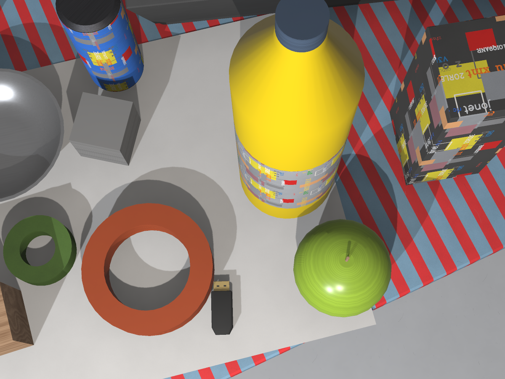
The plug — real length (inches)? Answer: Approximately 1.8 inches.
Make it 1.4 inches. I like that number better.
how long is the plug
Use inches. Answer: Estimated 1.8 inches.
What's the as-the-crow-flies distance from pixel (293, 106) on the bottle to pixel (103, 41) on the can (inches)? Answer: Estimated: 9.4 inches.
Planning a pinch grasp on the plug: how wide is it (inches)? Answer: That'd be about 0.7 inches.
